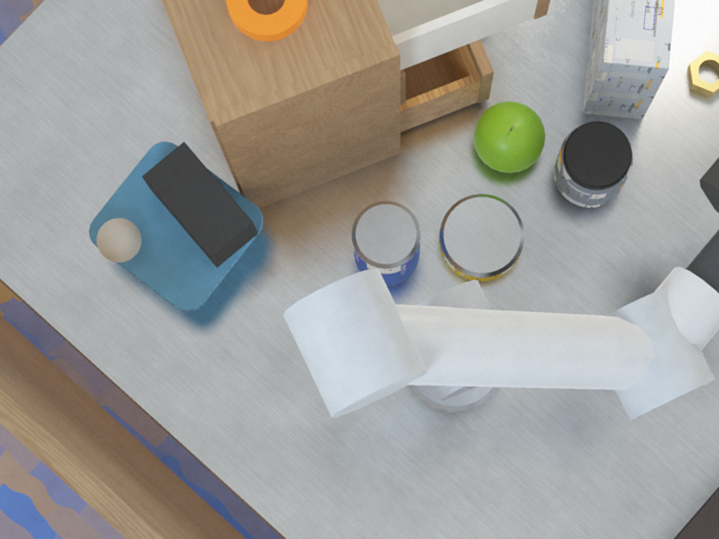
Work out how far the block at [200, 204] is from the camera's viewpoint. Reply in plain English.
1.91 m from the camera.
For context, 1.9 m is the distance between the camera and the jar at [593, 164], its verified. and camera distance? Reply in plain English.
You said it's 1.9 m.
